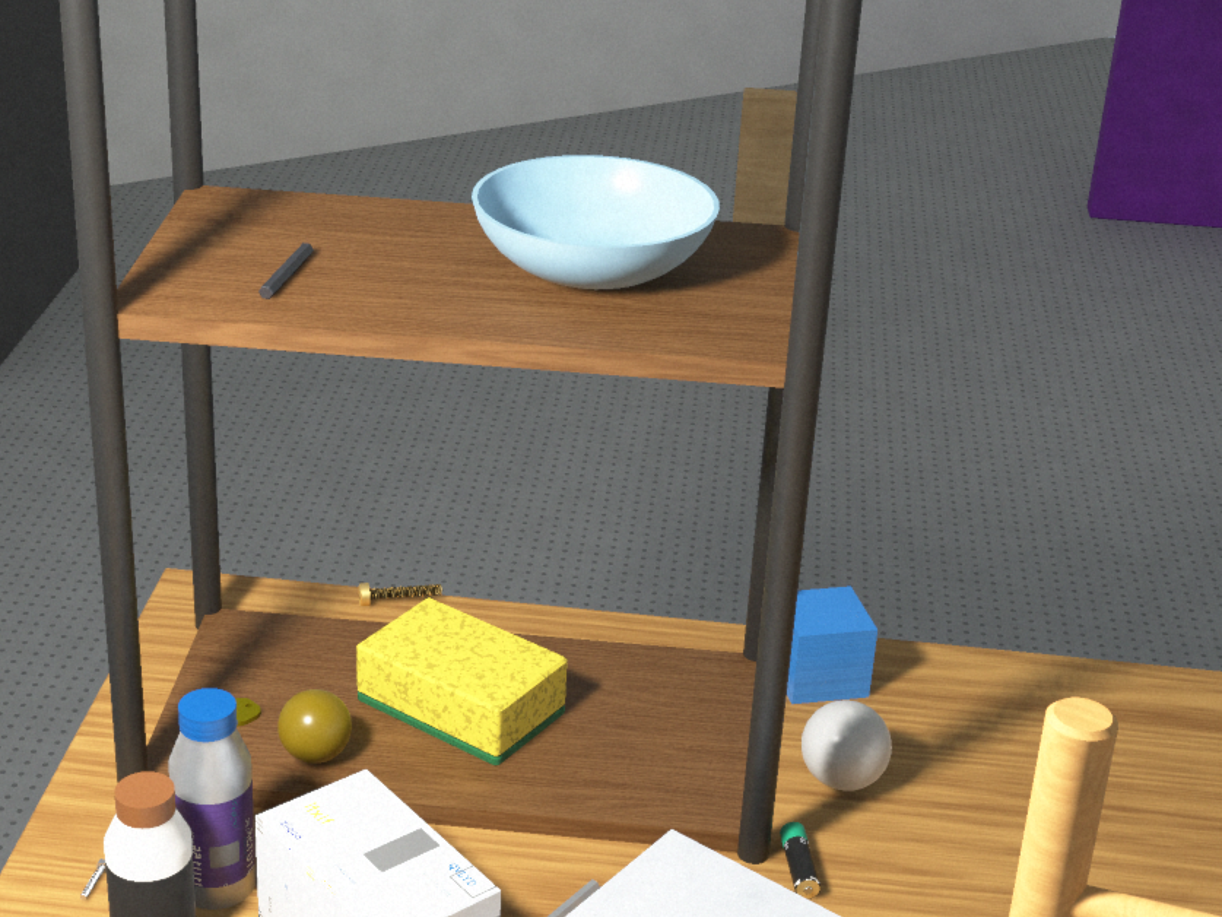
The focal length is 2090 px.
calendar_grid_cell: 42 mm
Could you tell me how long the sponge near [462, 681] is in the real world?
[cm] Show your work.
Depth ≈ 125.8 cm
Edge pixels: (367, 639), (552, 721)
Size in pixels = sqrt((552 - 367)^2 + (721 - 639)^2) = 202 px
Actual size = depth * size in pixels / focal length = 125.8 * 202 / 2090 = 12.2 cm
